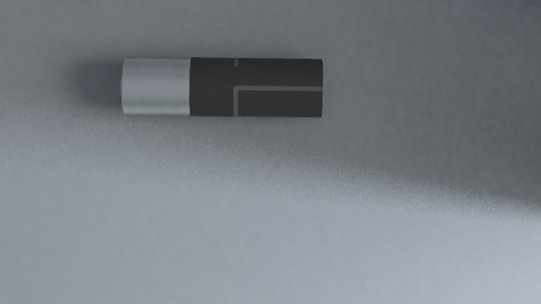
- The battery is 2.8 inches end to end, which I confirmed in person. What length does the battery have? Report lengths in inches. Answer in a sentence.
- The longest visible dimension of the battery is 2.8 inches.
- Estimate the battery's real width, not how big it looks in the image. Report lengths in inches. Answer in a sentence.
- The width across the battery works out to 0.8 inches.
